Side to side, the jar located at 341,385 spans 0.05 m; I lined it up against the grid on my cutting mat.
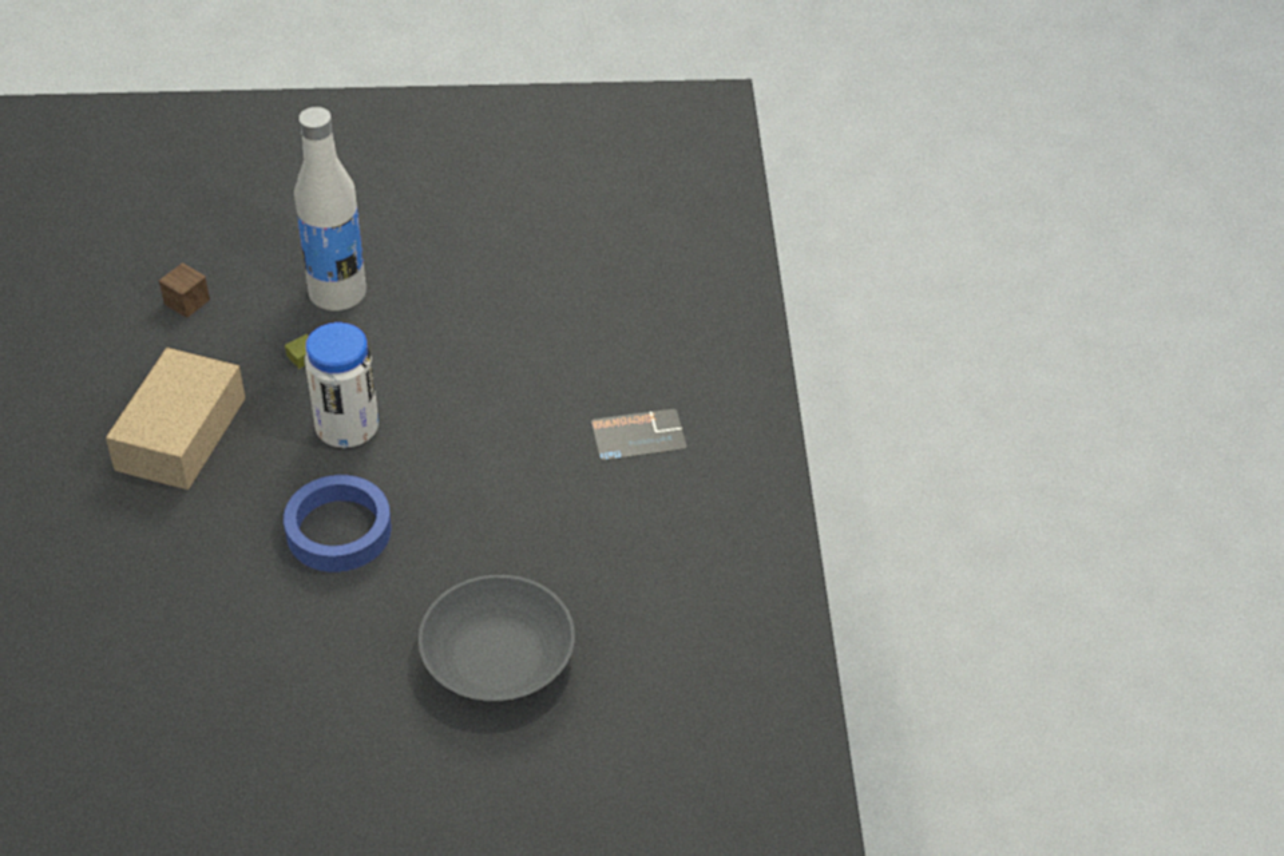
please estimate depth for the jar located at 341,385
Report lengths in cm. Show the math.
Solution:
Real span ≈ 5.0 cm, as given
Opposite edges: (310, 389), (371, 380)
Span in the image = √((371 - 310)² + (389 - 380)²) = 62 px
Focal length ≈ 2040 px
Distance = focal length × real span / span in the image = 2040 × 5.0 / 62 = 164.5 cm
